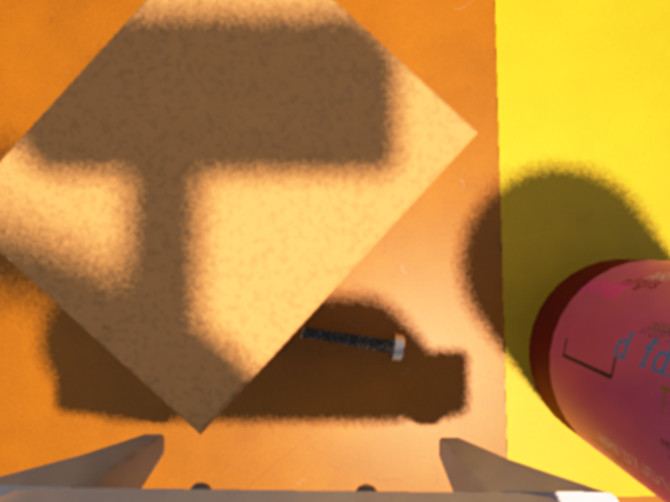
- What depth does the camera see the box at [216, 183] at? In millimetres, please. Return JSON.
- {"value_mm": 85}
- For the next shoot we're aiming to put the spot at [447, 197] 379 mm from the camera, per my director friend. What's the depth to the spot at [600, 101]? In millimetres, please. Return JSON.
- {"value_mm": 157}
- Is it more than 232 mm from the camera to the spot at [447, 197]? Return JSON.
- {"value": false}
